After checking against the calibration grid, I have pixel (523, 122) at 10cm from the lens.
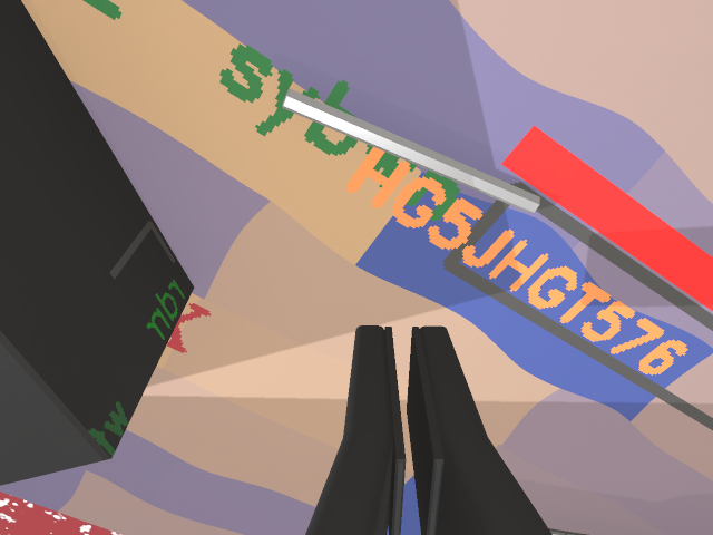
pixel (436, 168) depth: 10cm.
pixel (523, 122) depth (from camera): 10cm.
